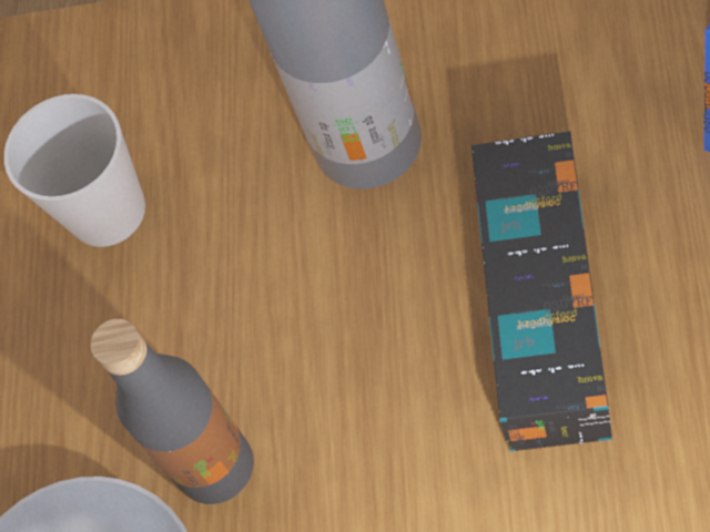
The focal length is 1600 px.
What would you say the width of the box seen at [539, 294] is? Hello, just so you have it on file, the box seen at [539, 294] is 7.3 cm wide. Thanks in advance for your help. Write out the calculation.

Physical span = 7.3 cm (your figure)
Answer: 7.3 cm
